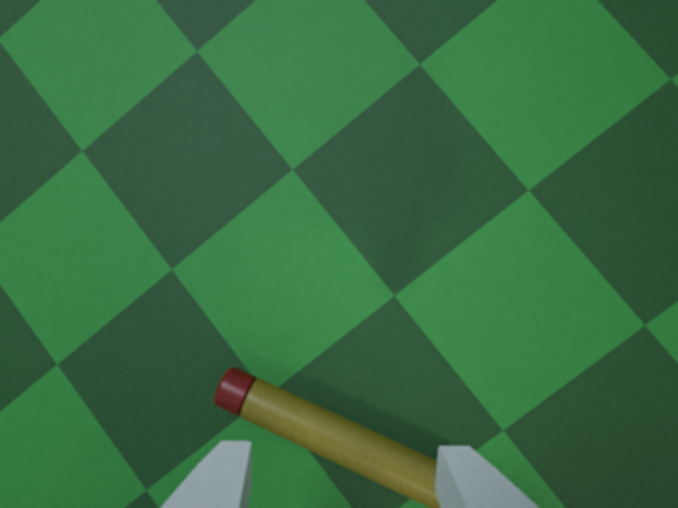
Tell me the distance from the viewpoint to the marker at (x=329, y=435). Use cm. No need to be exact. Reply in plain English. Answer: It's 16 centimetres away.
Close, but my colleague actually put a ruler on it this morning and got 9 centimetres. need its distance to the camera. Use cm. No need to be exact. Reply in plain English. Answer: According to the information above, 9 centimetres.
